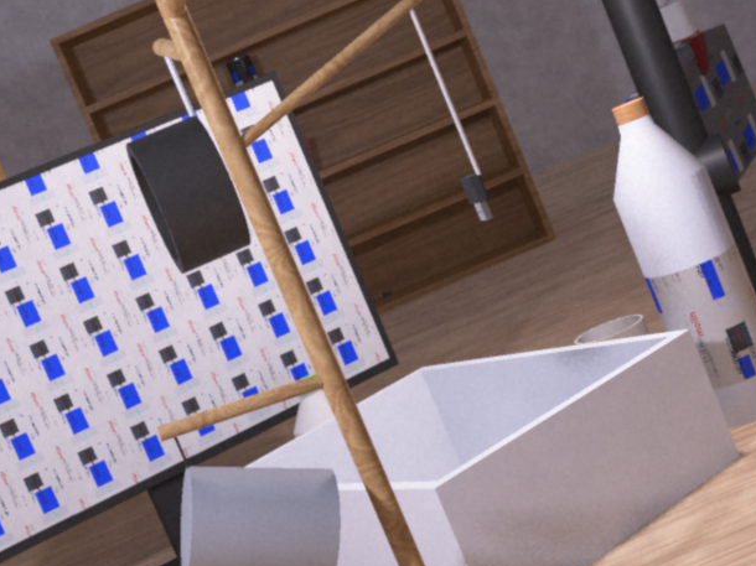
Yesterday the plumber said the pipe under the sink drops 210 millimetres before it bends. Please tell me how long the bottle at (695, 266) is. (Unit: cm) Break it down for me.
Depth ~ 130.9 cm
Edges: (627, 102), (754, 421)
Size in the image = sqrt((754 - 627)**2 + (421 - 102)**2) = 343 px
Focal length ~ 1430 px
Physical size = depth * size in the image / focal length = 130.9 * 343 / 1430 = 31.4 cm
